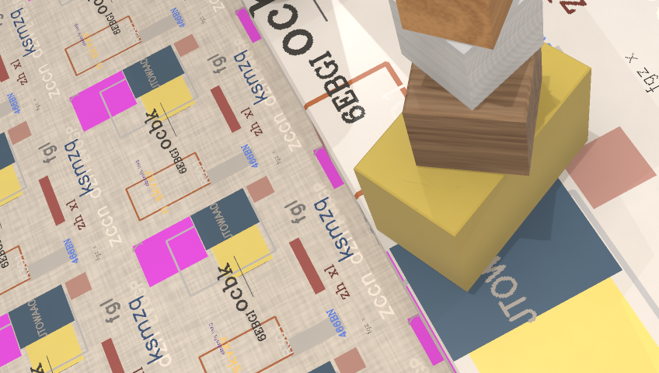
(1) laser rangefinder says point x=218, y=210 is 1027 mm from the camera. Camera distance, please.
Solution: 1027 mm
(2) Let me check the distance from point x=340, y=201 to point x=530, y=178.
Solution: Around 611 mm
